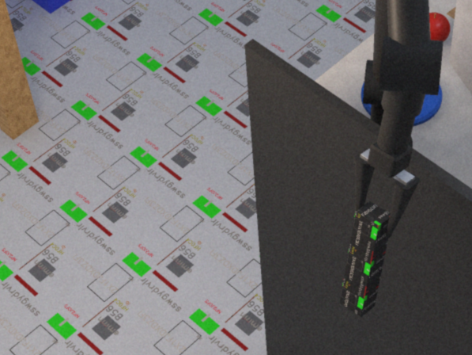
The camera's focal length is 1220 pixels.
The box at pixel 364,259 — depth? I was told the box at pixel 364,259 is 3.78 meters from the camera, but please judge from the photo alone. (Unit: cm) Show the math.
Real size ≈ 5.5 cm
Endpoints: (348, 256), (382, 262)
Size in pixels = sqrt((382 - 348)^2 + (262 - 256)^2) = 35 px
Depth = focal length * real size / size in pixels = 1220 * 5.5 / 35 = 191.7 cm
